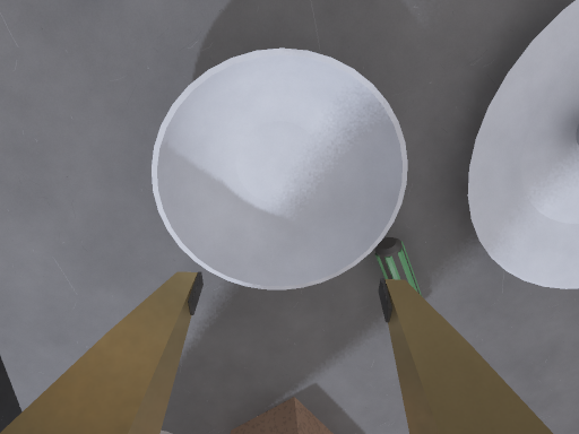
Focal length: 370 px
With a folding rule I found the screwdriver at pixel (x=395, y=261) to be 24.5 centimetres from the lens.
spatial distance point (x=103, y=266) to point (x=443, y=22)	25.4 centimetres
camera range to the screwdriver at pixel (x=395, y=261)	24.5 centimetres
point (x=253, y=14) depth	19.2 centimetres
